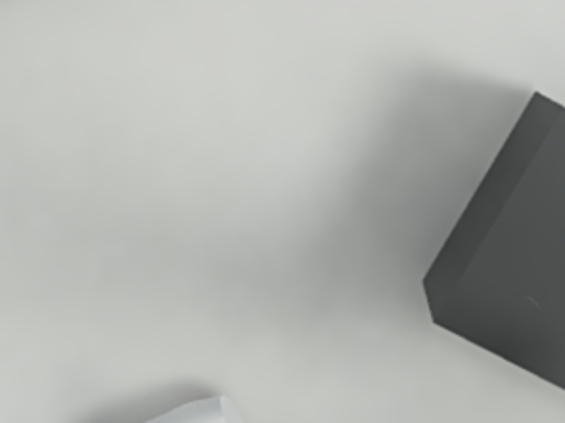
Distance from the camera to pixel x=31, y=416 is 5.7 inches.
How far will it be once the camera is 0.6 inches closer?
5.1 inches
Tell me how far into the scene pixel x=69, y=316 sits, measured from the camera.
5.5 inches
